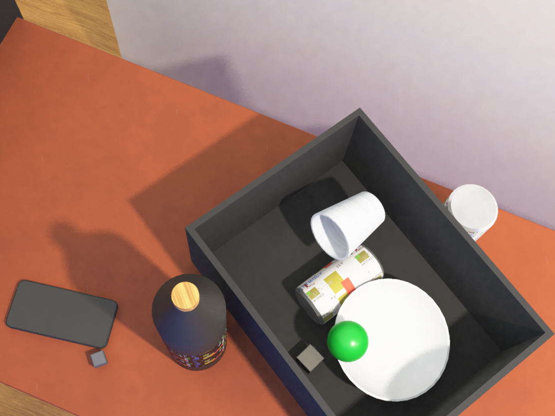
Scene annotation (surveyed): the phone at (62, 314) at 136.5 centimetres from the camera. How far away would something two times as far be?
273 centimetres.
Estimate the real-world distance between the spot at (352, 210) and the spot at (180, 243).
34.5 centimetres.
